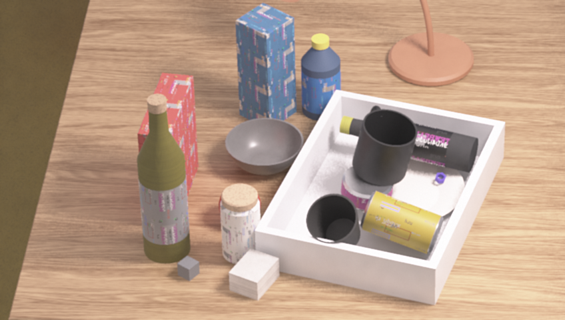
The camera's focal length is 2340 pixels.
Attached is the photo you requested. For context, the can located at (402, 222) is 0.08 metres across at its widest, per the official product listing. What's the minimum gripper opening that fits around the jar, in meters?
0.07
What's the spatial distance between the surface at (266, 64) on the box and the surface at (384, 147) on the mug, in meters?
0.38
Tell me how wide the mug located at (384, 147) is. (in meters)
0.11
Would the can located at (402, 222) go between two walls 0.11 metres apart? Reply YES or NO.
YES
